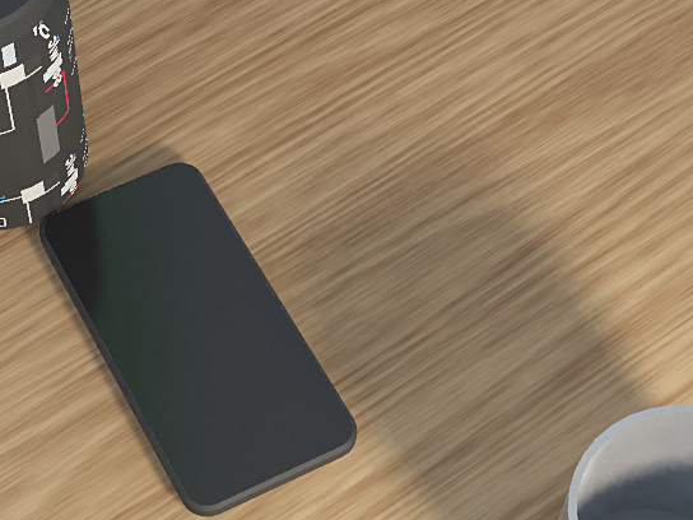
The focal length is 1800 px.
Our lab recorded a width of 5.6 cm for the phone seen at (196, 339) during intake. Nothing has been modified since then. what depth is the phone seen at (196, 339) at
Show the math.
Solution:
Physical size = 5.6 cm (your figure)
Edges: (116, 379), (274, 293)
Size in the image = sqrt((274 - 116)**2 + (379 - 293)**2) = 180 px
Depth = focal length * physical size / size in the image = 1800 * 5.6 / 180 = 56.0 cm
